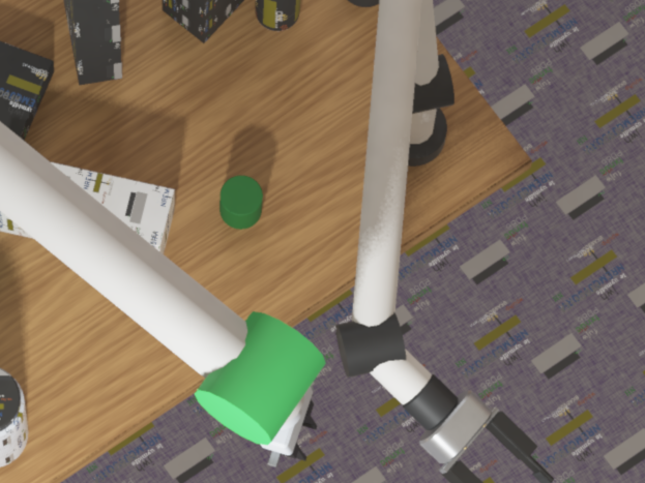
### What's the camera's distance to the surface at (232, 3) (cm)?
roughly 451 cm

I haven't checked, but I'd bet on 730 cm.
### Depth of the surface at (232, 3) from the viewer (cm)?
roughly 451 cm

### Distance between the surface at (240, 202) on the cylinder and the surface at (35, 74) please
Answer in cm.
roughly 29 cm

